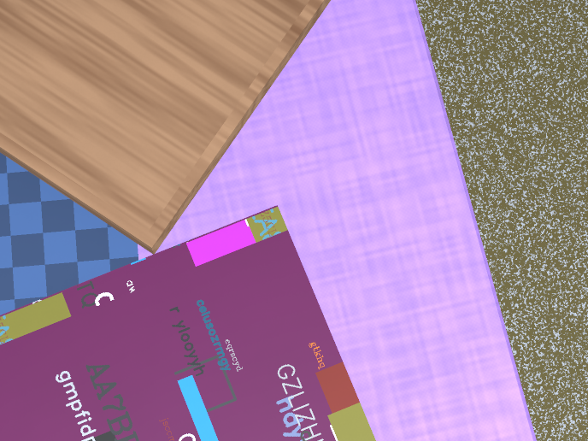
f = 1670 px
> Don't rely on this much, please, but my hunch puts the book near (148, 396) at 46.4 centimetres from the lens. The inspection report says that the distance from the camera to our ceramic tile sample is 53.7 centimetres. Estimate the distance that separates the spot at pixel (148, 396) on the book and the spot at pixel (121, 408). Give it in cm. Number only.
1.5
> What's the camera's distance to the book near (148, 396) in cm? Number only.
83
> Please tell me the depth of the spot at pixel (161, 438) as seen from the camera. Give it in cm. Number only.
82.6
